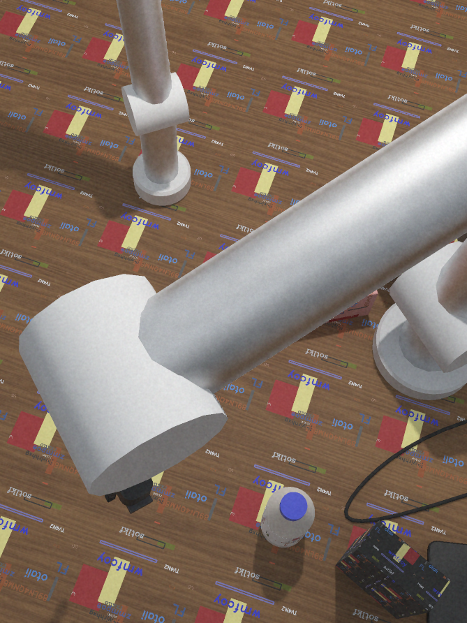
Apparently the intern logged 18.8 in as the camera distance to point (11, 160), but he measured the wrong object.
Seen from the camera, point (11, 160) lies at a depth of 48.5 in.
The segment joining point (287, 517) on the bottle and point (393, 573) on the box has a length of 5 in.
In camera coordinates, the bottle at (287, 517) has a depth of 35.7 in.
